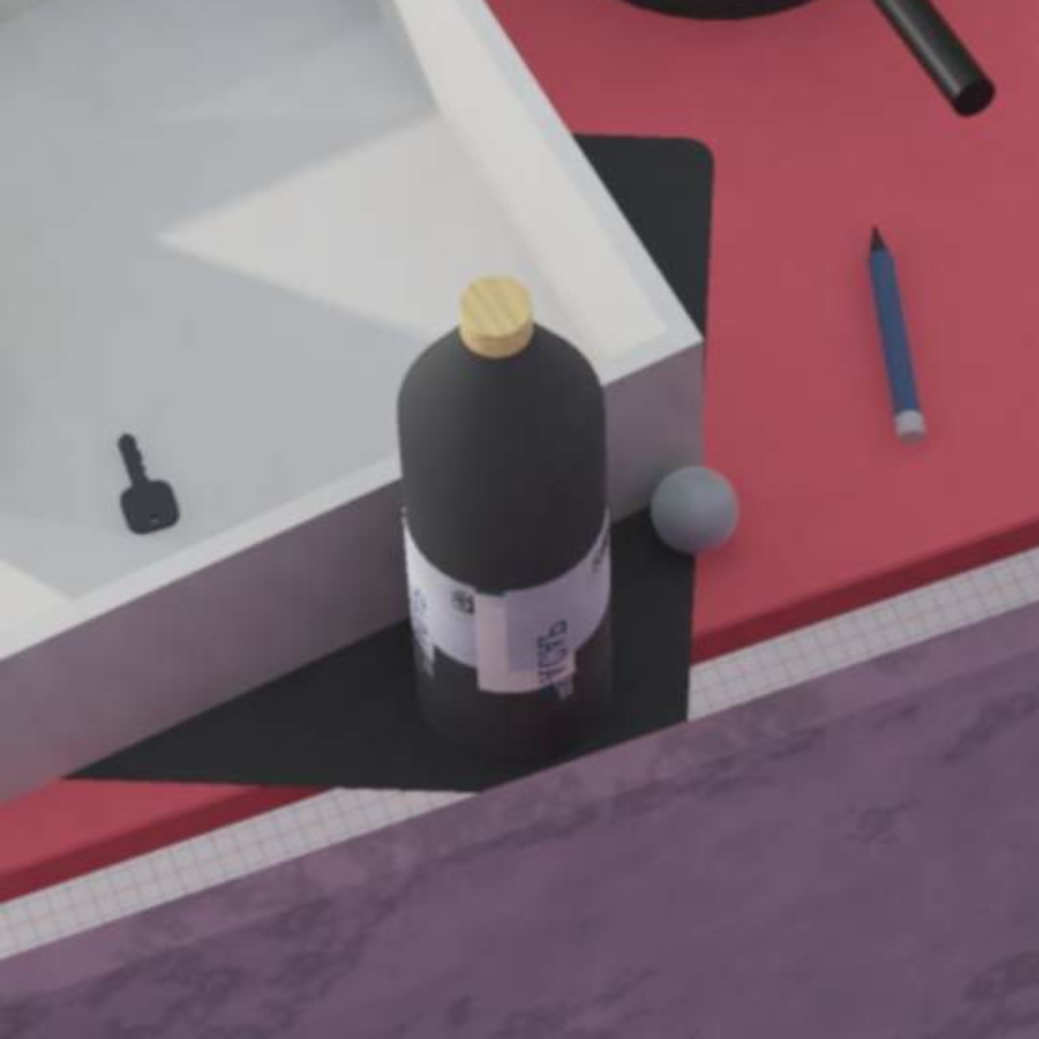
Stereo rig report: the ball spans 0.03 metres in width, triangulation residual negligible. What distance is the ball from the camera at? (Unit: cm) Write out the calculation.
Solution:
Physical span ≈ 3.0 cm (from the question)
Endpoints: (653, 510), (737, 510)
Apparent span = 737 - 653 = 84 px
Focal length ≈ 6240 px
Distance from the camera = focal length × physical span / apparent span = 6240 × 3.0 / 84 = 222.9 cm
